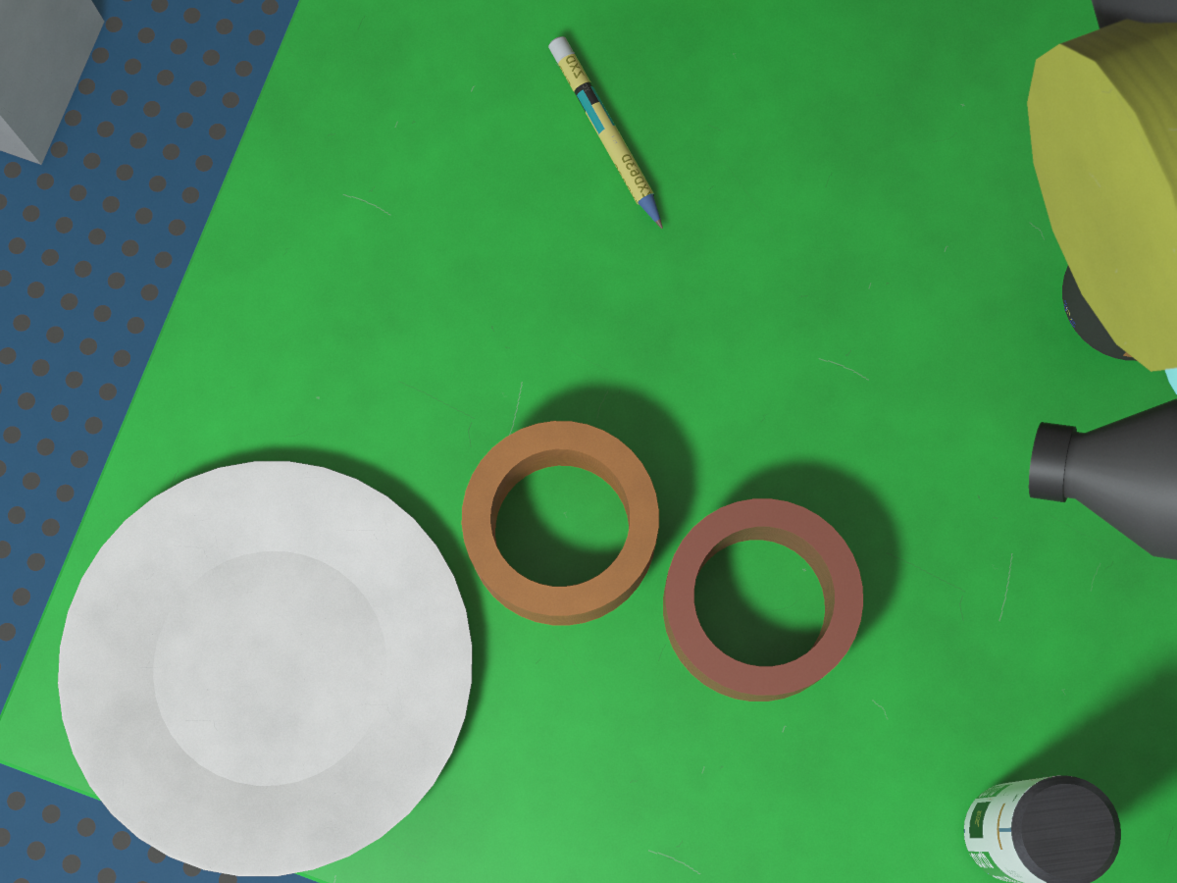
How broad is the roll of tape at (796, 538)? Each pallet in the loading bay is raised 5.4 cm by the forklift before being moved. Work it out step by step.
Distance ≈ 103.8 cm
Edge pixels: (669, 569), (857, 632)
Size in pixels = sqrt((857 - 669)^2 + (632 - 569)^2) = 198 px
Focal length ≈ 1930 px
True size = distance * size in pixels / focal length = 103.8 * 198 / 1930 = 10.6 cm
